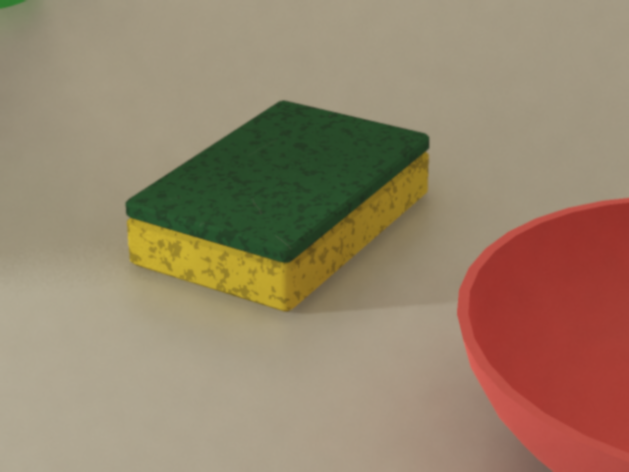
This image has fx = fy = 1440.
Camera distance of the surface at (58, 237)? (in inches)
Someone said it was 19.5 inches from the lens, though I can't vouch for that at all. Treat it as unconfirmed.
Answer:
19.9 inches
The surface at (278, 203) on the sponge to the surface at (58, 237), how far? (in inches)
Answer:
3.3 inches
